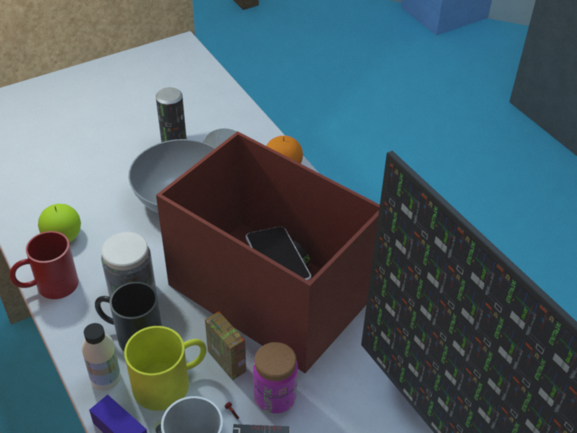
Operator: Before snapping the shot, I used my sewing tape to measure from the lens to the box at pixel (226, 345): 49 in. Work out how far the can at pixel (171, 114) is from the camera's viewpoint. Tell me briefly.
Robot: 63 in.
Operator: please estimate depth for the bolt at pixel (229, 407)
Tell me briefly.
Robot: The depth is 49.4 in.
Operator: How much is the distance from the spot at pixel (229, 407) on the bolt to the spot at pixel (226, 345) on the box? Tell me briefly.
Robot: 3.8 in
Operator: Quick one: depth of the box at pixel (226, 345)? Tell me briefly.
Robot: It's 49 in away.
